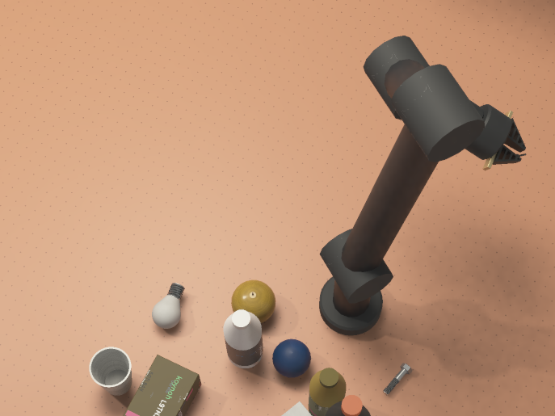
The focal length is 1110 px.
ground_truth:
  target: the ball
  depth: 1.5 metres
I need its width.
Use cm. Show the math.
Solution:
Depth = 150.0 cm, as given
Opposite edges: (272, 358), (310, 358)
Size in the image = 310 - 272 = 38 px
Actual size = depth · size in the image / focal length = 150.0 · 38 / 1110 = 5.1 cm
